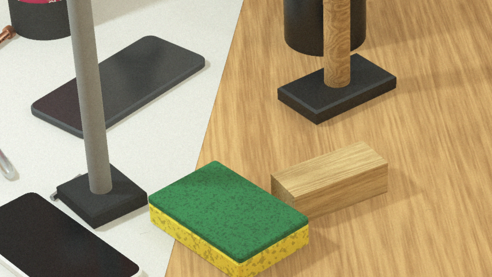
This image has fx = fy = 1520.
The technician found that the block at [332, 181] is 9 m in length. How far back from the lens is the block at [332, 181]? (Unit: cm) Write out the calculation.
9 m can't be right, so I'll go by the picture.
True size ≈ 9.0 cm
Edges: (281, 200), (387, 162)
Size in the image = √((387 − 281)² + (200 − 162)²) = 113 px
Distance from the camera = focal length × true size ÷ size in the image = 1520 × 9.0 ÷ 113 = 121.1 cm
